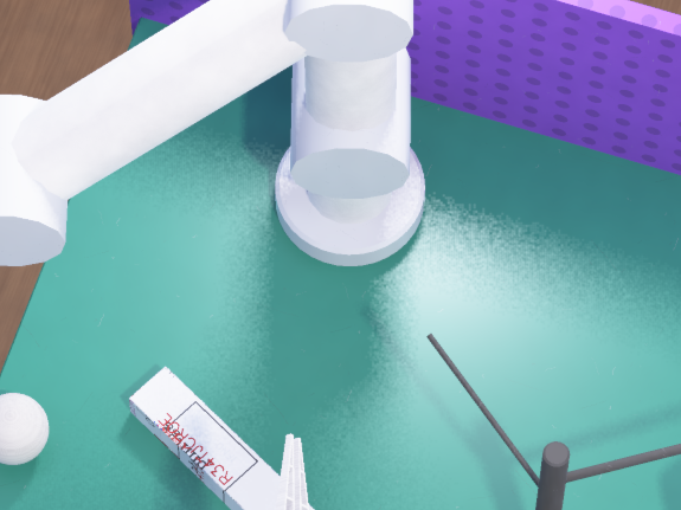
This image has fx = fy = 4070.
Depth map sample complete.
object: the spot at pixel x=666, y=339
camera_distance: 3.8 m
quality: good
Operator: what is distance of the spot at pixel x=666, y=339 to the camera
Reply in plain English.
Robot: The spot at pixel x=666, y=339 sits 3.8 m from the camera.
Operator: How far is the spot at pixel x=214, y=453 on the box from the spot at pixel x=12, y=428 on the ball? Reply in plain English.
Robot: The segment joining the spot at pixel x=214, y=453 on the box and the spot at pixel x=12, y=428 on the ball has a length of 0.19 m.
